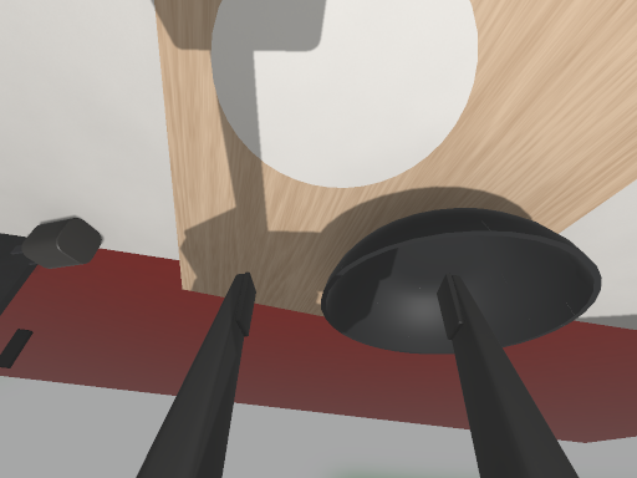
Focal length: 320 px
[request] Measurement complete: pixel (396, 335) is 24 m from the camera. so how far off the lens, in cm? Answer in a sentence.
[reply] It looks closer to 24.4 cm, so I'd double-check that 24 m.
